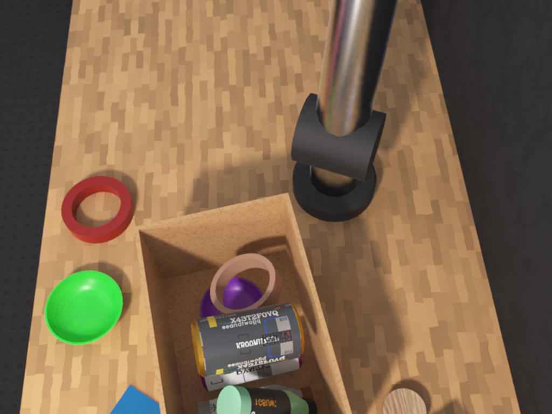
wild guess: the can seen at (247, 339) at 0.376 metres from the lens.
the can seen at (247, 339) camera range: 0.701 metres
